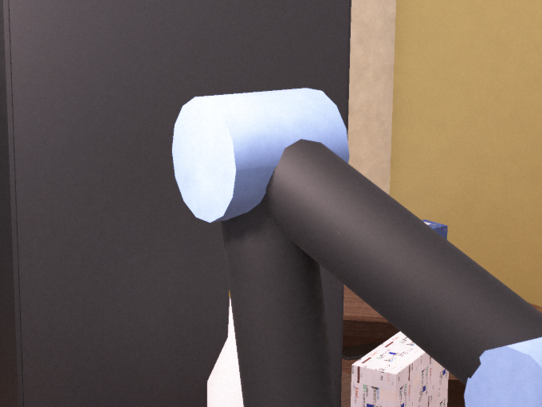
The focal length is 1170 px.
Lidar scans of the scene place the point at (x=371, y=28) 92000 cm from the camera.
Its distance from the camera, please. Roughly 546.6 cm. The 92000 cm figure must have the wrong number or unit.
